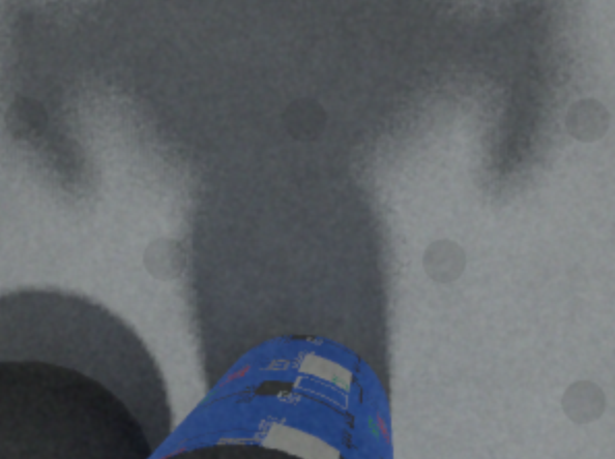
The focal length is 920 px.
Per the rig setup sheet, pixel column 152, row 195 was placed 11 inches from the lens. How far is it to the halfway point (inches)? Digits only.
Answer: 5.5
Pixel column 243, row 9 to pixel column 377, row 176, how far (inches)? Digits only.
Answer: 2.5
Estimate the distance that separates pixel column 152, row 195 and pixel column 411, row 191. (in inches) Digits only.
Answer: 3.1
